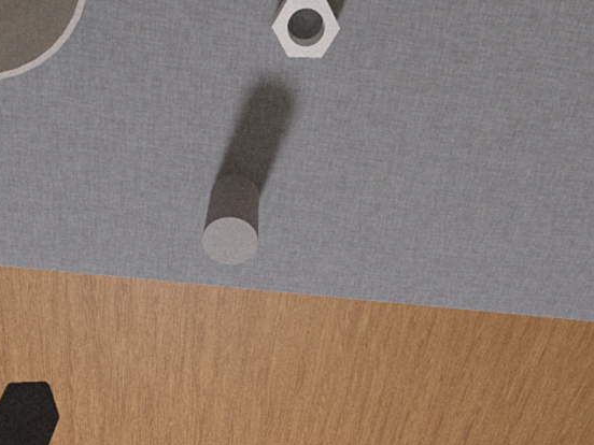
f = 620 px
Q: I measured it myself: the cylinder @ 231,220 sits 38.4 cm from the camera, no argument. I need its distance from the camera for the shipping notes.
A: The answer is 38.4 cm.
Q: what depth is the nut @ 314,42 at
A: That's 38 cm.
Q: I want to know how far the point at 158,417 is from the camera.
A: The depth is 177.5 cm.
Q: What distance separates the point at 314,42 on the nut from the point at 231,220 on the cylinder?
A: Straight line: 12 cm.
